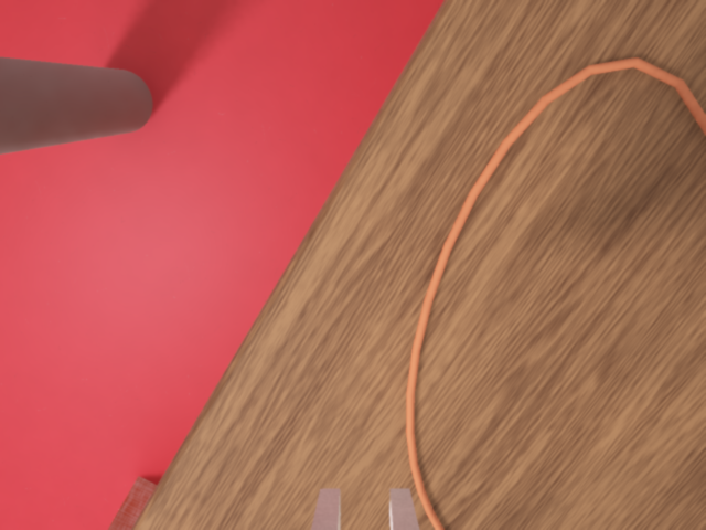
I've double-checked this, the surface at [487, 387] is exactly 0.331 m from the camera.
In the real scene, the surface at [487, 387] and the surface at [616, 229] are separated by 0.112 m, point to point.
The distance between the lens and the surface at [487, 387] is 0.331 m.
